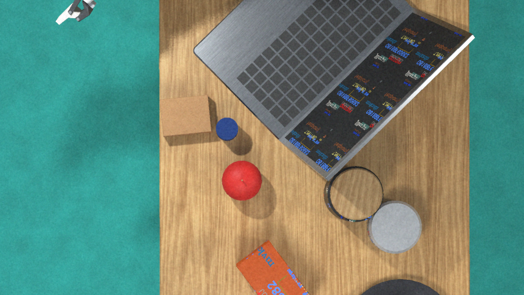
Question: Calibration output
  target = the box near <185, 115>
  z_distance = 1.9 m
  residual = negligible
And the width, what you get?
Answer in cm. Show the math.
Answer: Depth ≈ 190.0 cm (as stated)
Edges: (161, 118), (209, 113)
Span in the image = √((209 − 161)² + (118 − 113)²) = 48 px
Focal length ≈ 1230 px
Actual span = depth × span in the image / focal length = 190.0 × 48 / 1230 = 7.4 cm
